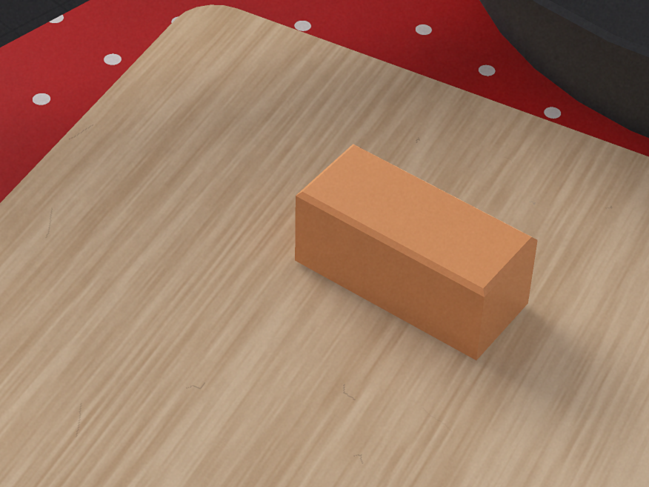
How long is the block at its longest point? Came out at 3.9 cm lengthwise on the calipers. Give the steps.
Physical span ~ 3.9 cm (as stated)
So the length is 3.9 cm.
